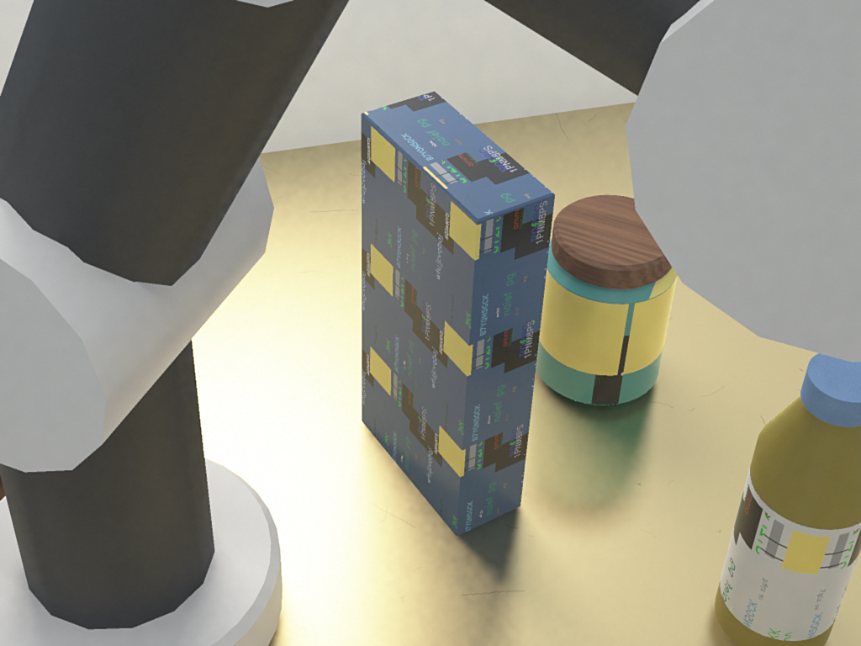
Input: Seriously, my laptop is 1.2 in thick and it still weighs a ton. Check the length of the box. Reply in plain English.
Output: The longest visible dimension of the box is 7.9 in.
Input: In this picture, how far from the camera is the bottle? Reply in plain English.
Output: Seen from the camera, the bottle lies at a depth of 21.6 in.
